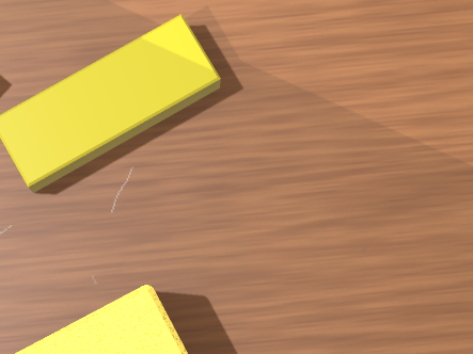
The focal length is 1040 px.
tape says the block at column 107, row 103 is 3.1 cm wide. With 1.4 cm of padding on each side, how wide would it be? 5.9 cm
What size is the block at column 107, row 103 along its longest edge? 8 cm
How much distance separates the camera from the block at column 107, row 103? 38.2 cm
